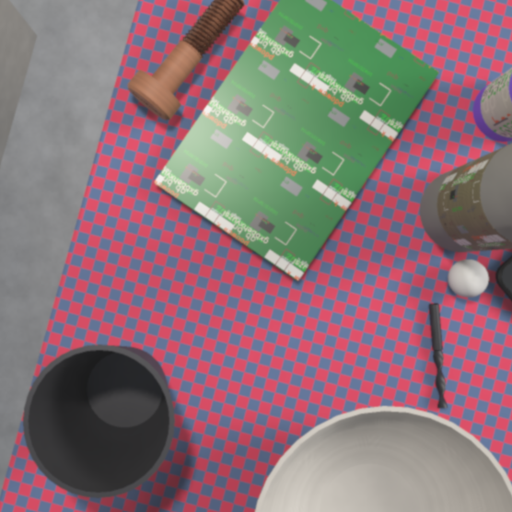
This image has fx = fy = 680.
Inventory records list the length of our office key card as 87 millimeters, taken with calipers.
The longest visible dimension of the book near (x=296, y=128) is 180 millimeters.
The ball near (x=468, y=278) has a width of 26 millimeters.
